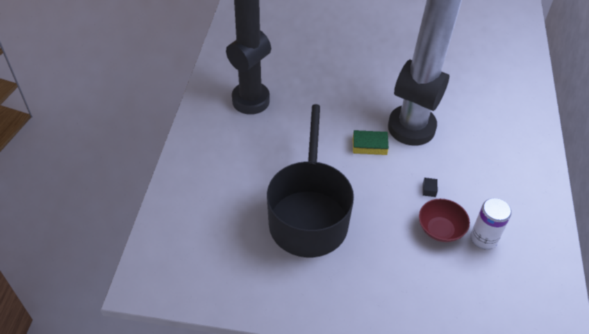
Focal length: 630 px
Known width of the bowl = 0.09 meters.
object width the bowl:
0.09 meters
